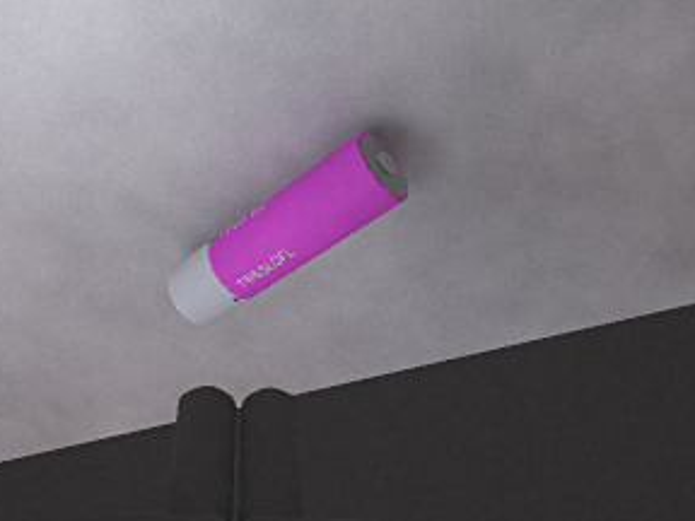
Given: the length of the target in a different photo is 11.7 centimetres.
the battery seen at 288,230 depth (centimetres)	17.2
